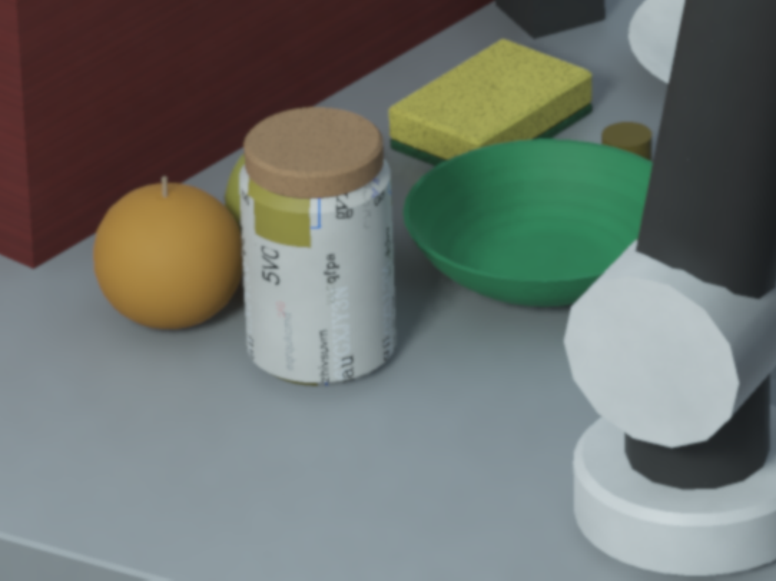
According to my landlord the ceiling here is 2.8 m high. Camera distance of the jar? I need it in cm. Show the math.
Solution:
Actual size ≈ 13.5 cm
Edges: (312, 107), (322, 385)
Apparent size = √((322 − 312)² + (385 − 107)²) = 278 px
Focal length ≈ 6210 px
Distance = focal length × actual size ÷ apparent size = 6210 × 13.5 ÷ 278 = 301.6 cm
